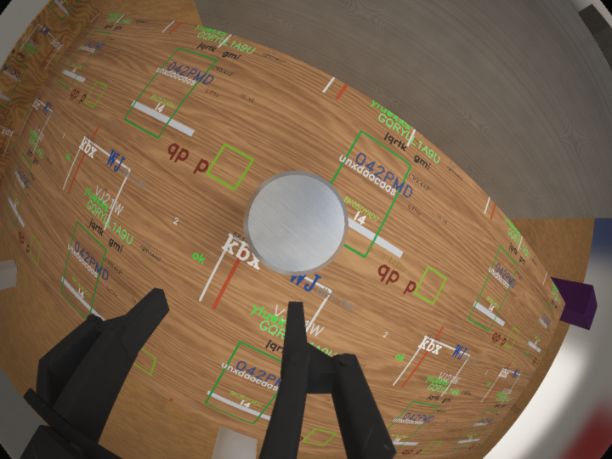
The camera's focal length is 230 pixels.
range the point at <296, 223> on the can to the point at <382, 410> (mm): 354
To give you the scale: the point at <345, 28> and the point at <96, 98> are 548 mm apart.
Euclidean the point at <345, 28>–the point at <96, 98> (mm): 548
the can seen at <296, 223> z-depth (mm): 147
